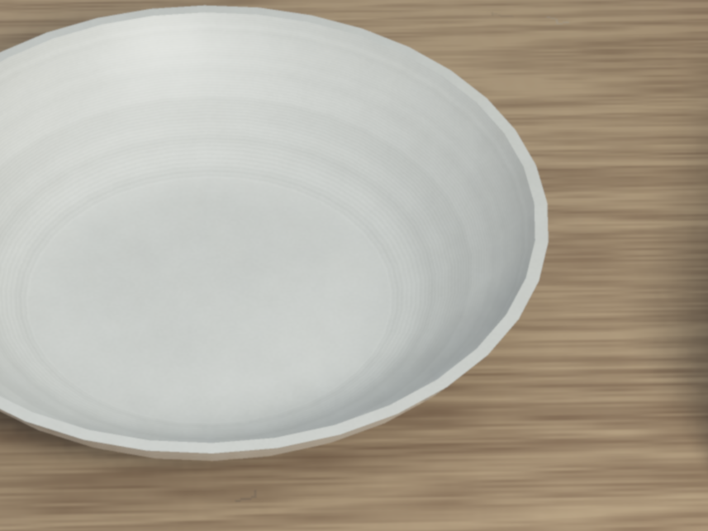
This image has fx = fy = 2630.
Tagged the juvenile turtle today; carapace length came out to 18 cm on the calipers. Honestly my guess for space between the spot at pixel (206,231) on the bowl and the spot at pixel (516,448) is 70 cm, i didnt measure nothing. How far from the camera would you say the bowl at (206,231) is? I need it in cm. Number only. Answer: 64
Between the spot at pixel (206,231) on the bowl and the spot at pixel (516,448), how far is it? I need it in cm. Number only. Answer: 10
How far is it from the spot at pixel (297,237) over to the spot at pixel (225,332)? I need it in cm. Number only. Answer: 4
